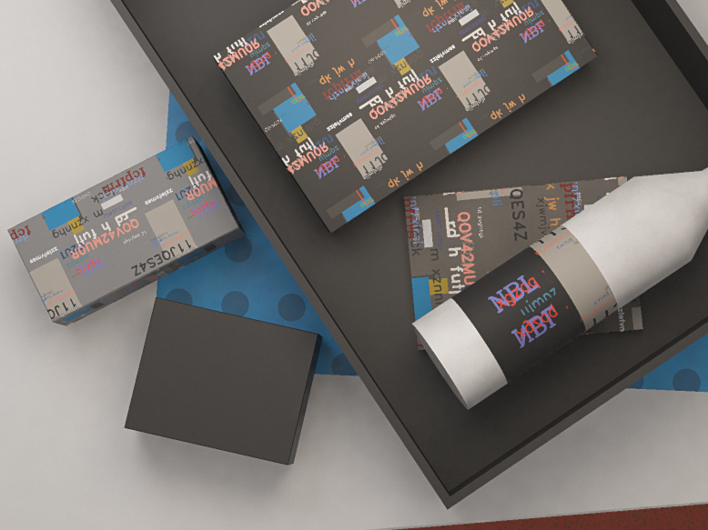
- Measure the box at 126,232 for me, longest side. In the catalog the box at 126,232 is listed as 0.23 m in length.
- 0.23 m.
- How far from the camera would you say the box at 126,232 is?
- About 2.14 m.
